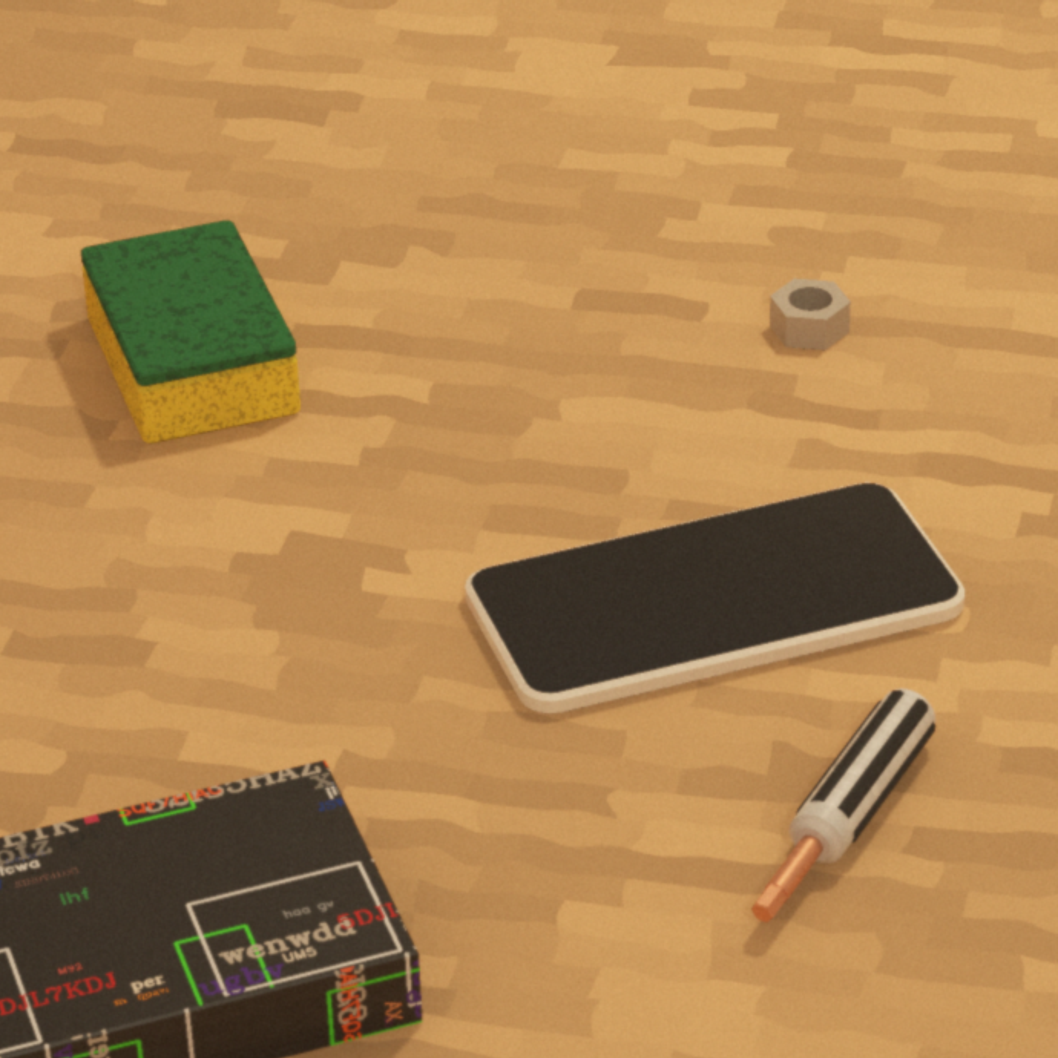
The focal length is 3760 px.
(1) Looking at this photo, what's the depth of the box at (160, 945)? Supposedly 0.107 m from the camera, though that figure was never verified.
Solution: 1.087 m
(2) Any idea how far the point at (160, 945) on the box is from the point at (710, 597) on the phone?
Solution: 0.252 m
